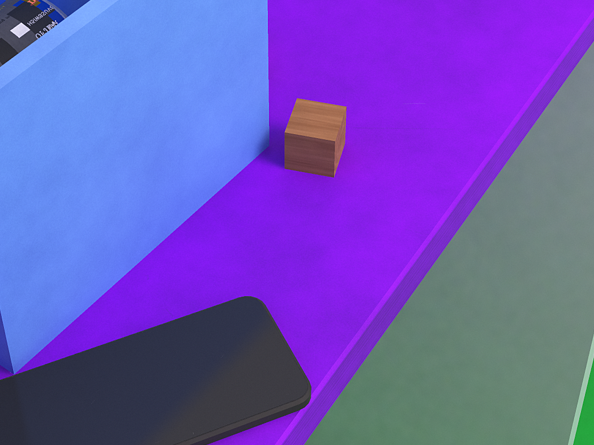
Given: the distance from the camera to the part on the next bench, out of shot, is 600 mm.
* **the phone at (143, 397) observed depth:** 731 mm
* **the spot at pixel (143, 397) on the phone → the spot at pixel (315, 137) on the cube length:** 177 mm
